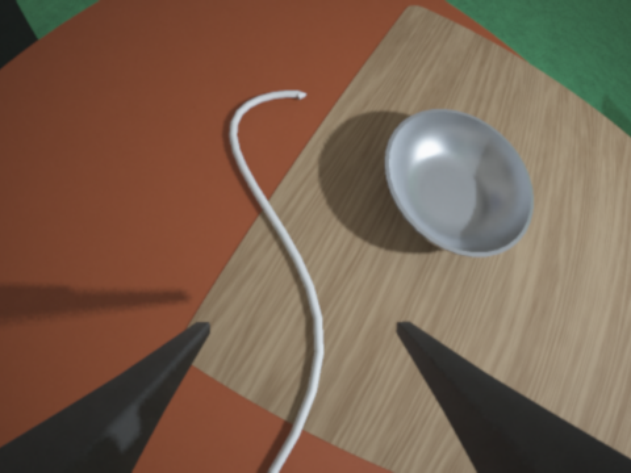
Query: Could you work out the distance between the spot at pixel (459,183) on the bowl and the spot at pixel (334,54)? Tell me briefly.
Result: Looks like 174 millimetres.
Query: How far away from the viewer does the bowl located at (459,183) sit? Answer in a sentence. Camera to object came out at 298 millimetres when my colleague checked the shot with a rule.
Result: That's 298 millimetres.
